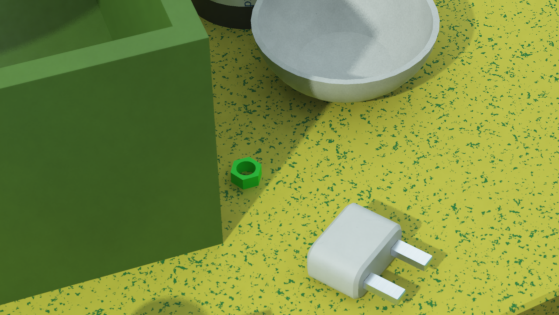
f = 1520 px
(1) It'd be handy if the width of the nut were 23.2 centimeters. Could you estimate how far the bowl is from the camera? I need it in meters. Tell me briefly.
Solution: Measured from the camera, the bowl is 0.753 m away.
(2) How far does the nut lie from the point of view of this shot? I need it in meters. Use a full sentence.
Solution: Seen from the camera, the nut lies at a depth of 0.696 m.
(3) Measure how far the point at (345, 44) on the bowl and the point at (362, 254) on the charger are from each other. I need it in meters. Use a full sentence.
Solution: As the crow flies, the point at (345, 44) on the bowl to the point at (362, 254) on the charger is 0.151 m.
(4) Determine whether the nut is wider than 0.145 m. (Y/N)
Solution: N
